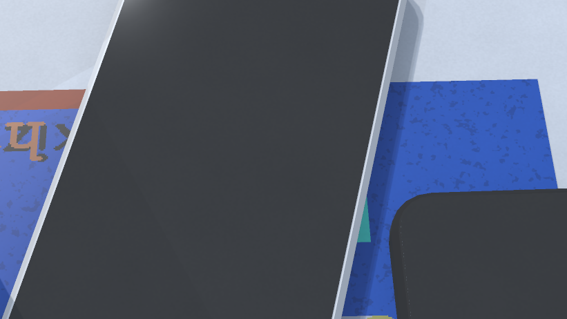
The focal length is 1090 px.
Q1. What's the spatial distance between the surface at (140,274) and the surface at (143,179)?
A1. Roughly 2.4 cm in a straight line.

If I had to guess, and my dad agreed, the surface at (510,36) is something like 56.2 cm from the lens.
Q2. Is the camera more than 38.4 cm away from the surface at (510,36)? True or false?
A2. False

